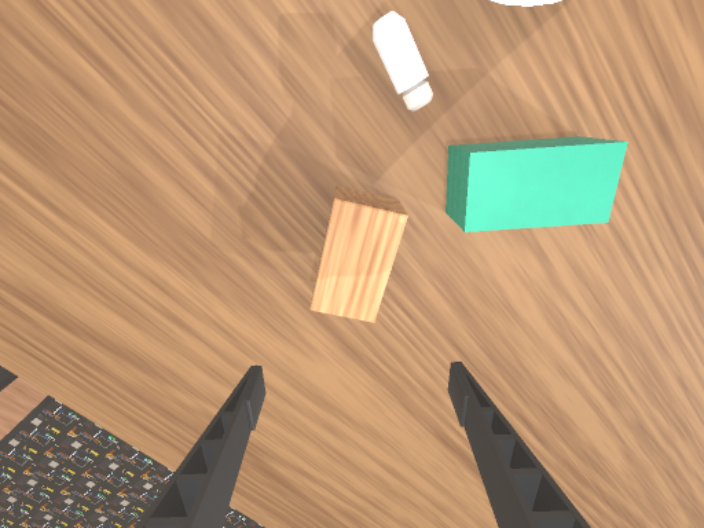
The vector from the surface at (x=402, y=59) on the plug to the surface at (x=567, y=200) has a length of 5.3 inches.
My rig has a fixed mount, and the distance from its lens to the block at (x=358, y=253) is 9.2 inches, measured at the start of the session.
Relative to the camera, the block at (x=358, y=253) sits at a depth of 9.2 inches.
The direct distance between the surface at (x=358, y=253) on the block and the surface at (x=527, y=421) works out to 11 inches.
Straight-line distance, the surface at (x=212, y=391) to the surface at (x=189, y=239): 6.2 inches.
